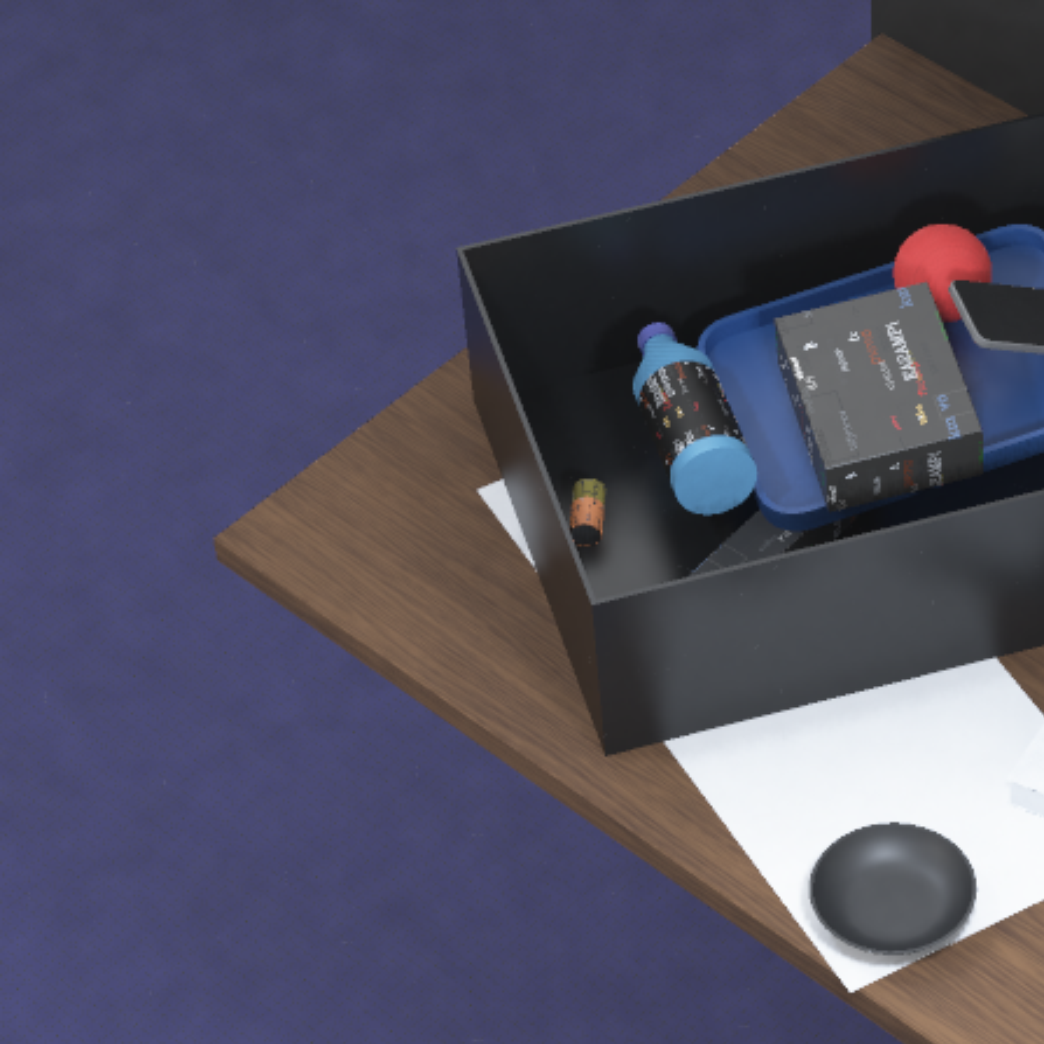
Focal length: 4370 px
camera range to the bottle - 3.37 m
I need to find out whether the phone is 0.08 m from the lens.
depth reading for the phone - 3.42 m
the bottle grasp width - 0.07 m
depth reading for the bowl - 3.19 m
